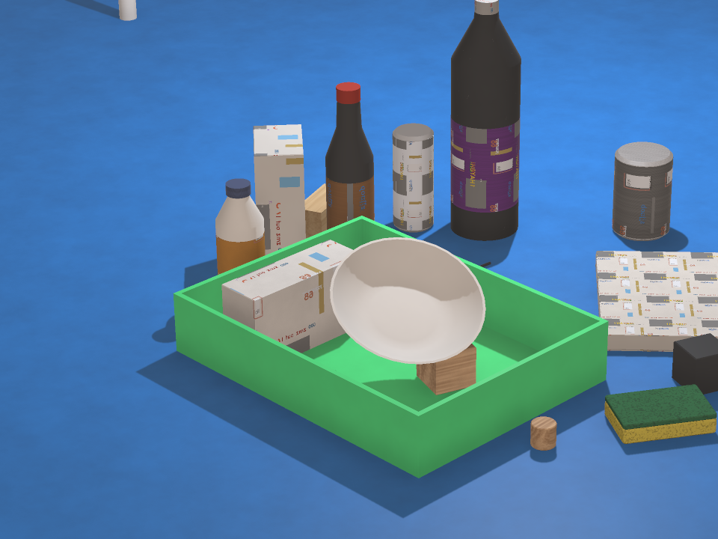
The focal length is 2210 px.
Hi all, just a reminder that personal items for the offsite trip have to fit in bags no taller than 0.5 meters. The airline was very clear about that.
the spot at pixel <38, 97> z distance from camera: 3.3 meters
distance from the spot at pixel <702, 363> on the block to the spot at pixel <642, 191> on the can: 0.4 meters
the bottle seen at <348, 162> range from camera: 2.7 meters
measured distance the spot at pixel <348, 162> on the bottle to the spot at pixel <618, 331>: 0.4 meters
